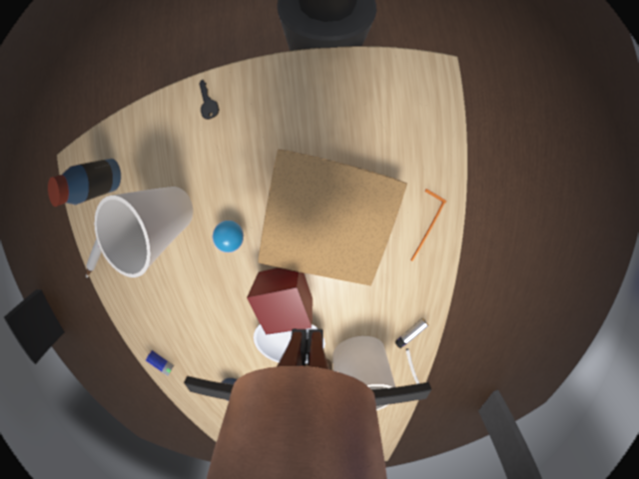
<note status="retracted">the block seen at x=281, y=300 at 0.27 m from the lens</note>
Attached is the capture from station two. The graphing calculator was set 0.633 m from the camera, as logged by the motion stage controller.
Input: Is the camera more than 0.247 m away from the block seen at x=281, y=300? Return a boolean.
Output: false
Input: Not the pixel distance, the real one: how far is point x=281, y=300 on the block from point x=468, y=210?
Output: 0.972 m
